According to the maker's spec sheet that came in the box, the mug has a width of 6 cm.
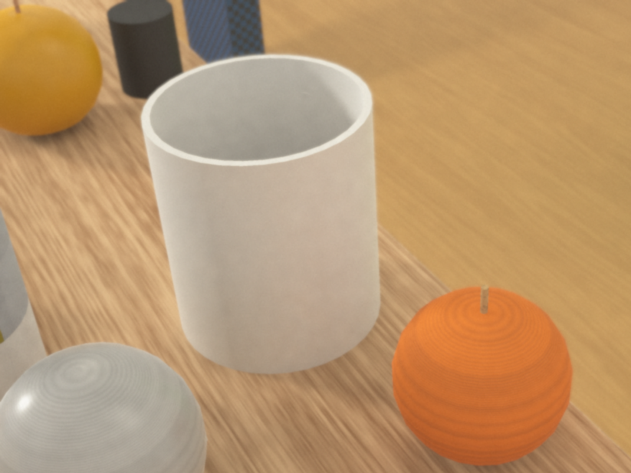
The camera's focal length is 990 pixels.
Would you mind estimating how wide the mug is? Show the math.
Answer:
Actual size ≈ 6.0 cm (given)
Answer: 6.0 cm
